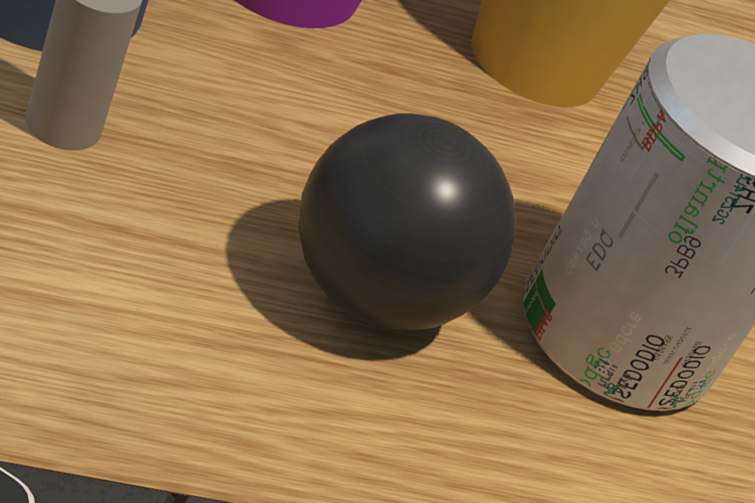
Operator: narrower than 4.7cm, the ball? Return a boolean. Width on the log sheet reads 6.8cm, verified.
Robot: False
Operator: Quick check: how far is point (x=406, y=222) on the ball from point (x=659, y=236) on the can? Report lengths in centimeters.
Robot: Approx. 8cm.
